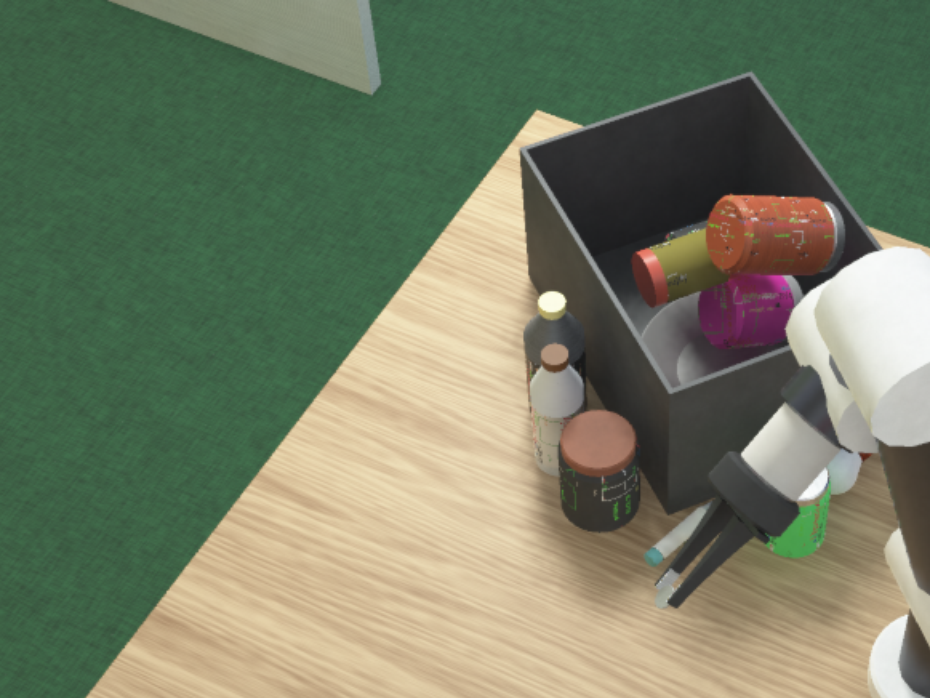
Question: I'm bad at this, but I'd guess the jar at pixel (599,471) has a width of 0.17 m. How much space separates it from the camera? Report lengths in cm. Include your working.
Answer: True size ≈ 8.7 cm
Edges: (559, 471), (639, 471)
Size in the image = 639 − 559 = 80 px
Focal length ≈ 1900 px
Depth = focal length × true size / size in the image = 1900 × 8.7 / 80 = 206.6 cm
